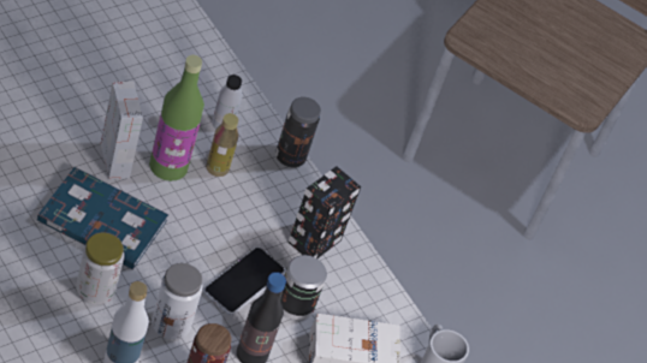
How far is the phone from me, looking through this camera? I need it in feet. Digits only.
11.7

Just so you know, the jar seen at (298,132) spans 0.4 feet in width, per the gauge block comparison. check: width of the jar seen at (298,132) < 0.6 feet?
yes

